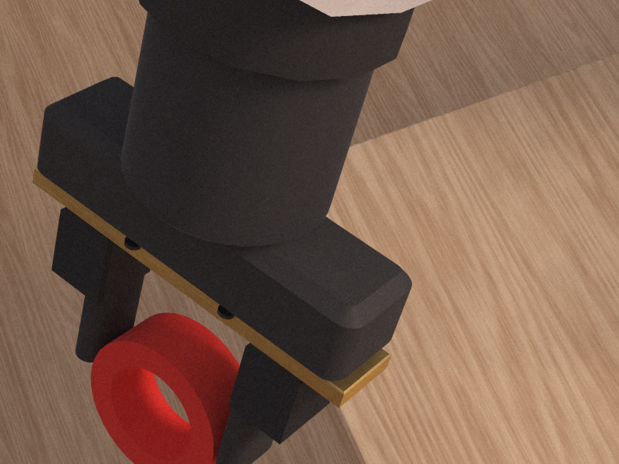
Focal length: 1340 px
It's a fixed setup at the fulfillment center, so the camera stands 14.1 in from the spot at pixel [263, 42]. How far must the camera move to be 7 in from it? 7.1 in
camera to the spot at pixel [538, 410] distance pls 34.5 in
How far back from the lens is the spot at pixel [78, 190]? 17.9 in
